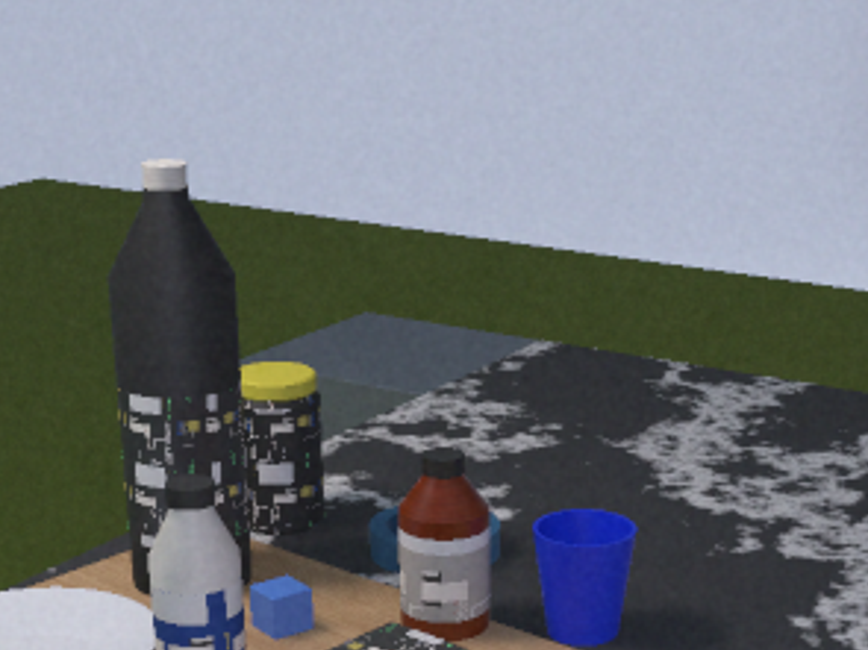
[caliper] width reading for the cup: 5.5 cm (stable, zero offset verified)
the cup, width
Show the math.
Actual span ≈ 5.5 cm (as stated)
Answer: 5.5 cm
